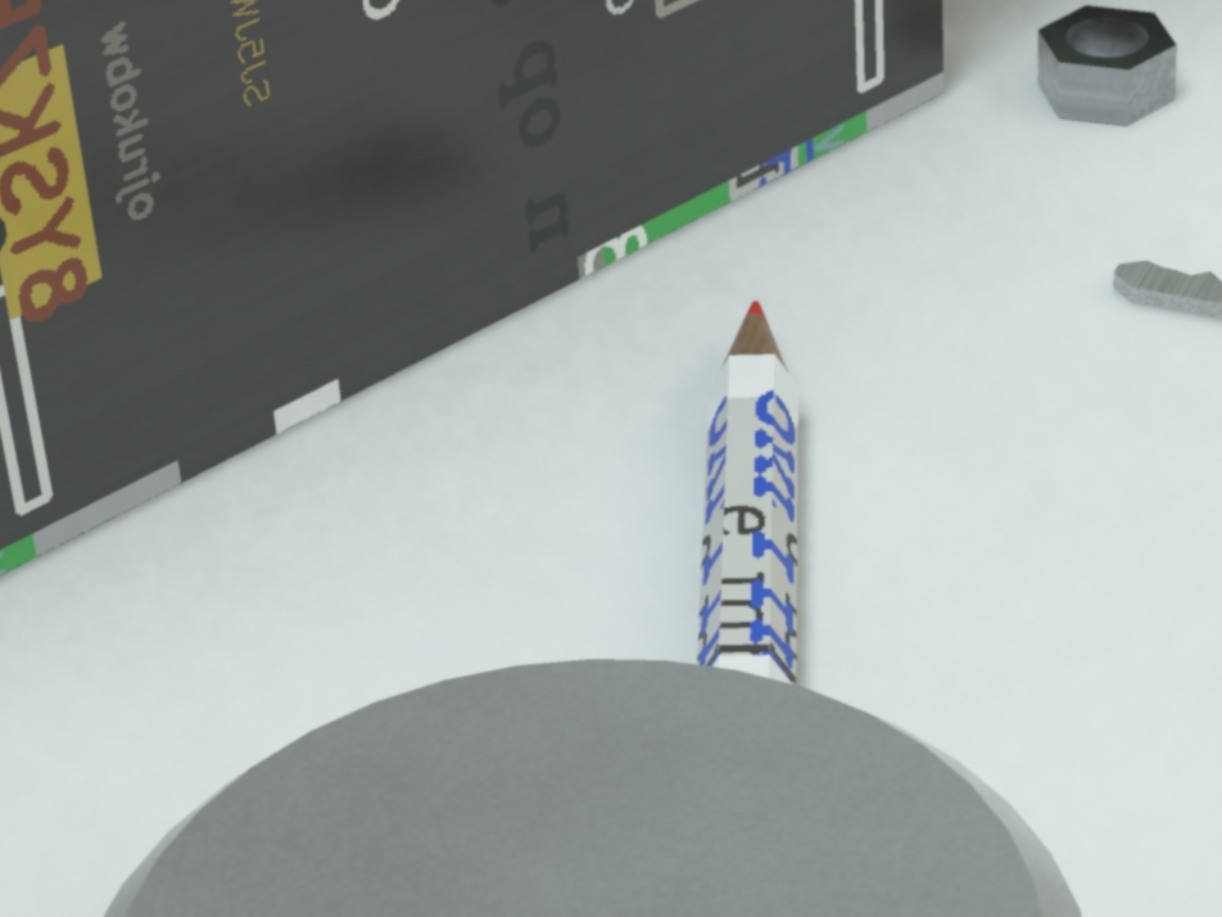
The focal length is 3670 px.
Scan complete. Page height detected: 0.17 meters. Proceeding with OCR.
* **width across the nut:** 0.018 meters
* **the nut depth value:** 0.472 meters
